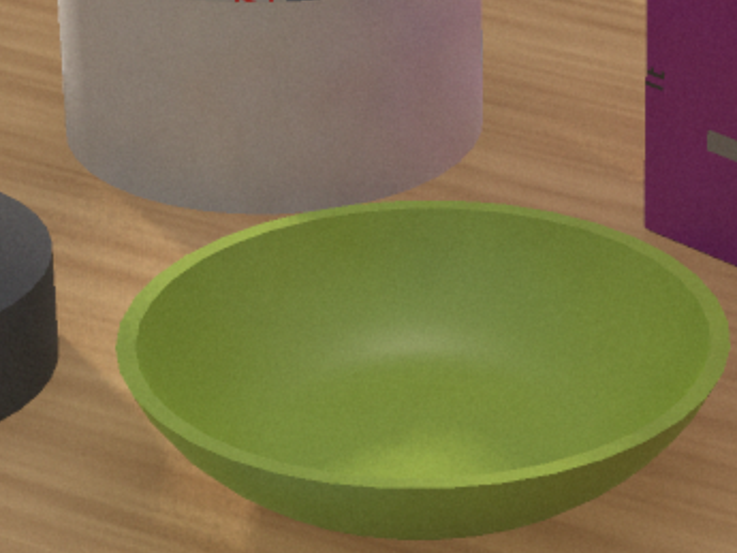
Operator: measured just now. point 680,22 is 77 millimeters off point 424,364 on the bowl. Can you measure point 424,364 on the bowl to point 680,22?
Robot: Straight line: 77 millimeters.
